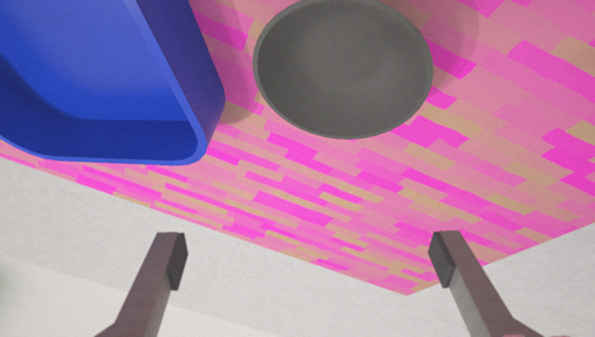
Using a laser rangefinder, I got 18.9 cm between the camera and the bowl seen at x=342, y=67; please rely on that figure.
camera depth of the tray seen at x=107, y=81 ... 22.8 cm.
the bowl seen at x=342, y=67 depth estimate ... 18.9 cm.
